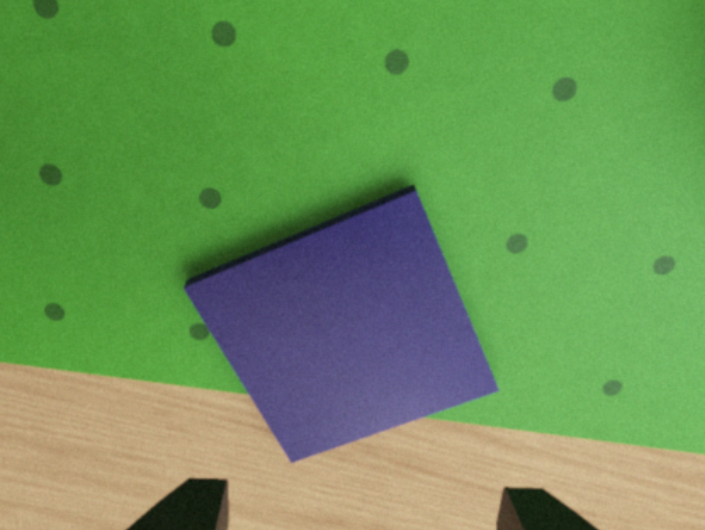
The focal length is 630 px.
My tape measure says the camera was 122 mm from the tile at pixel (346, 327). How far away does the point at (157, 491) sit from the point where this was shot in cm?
Roughly 14.4 cm.
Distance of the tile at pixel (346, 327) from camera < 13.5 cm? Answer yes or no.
Yes.
